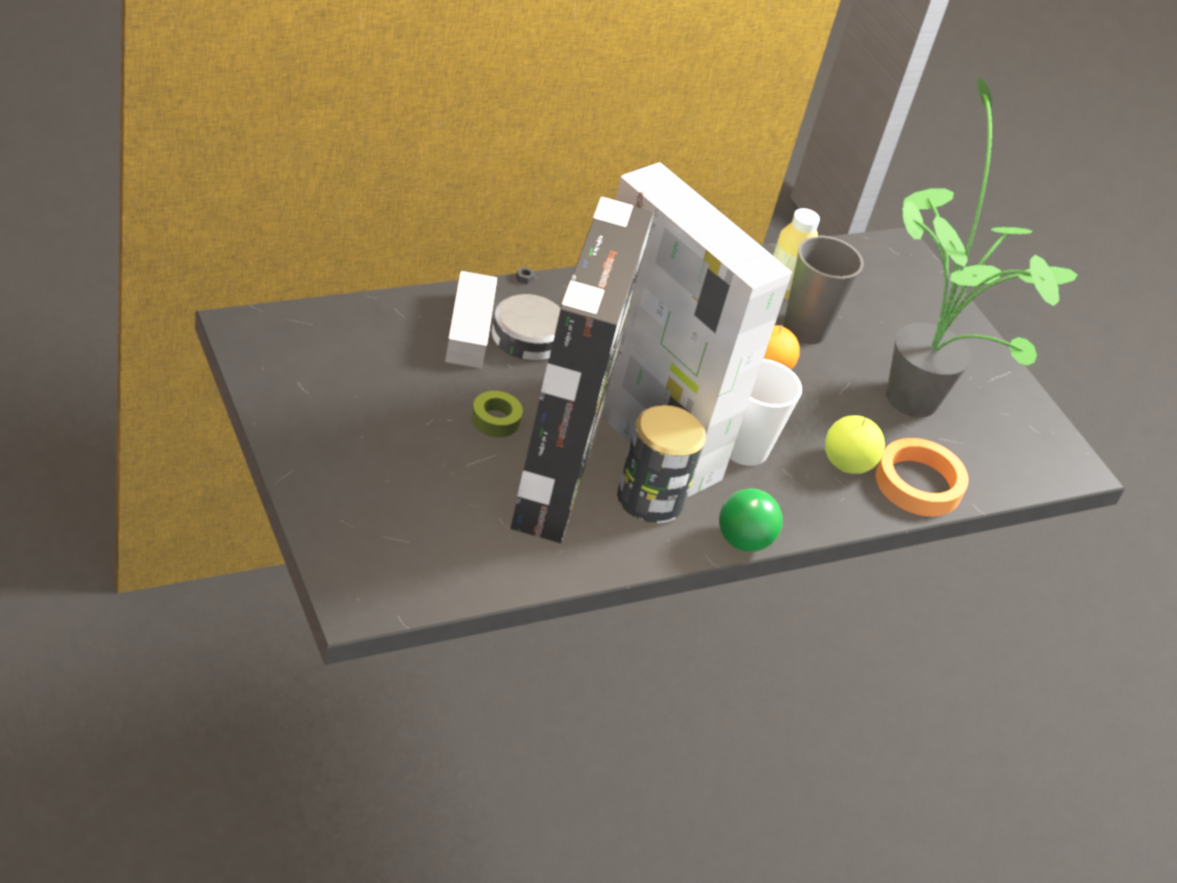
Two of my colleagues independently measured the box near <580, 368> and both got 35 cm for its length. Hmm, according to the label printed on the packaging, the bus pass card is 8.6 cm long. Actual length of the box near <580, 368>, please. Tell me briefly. Based on your figure, 35 cm.
